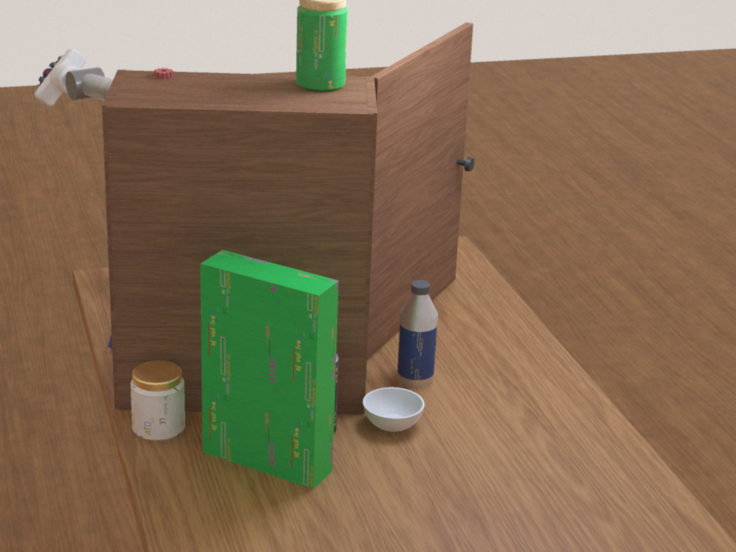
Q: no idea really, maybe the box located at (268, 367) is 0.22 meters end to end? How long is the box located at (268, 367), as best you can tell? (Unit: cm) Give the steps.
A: Depth ≈ 209.5 cm
Edge pixels: (263, 472), (270, 262)
Apparent span = sqrt((270 - 263)^2 + (472 - 262)^2) = 210 px
Focal length ≈ 1450 px
Physical span = depth * apparent span / focal length = 209.5 * 210 / 1450 = 30.3 cm
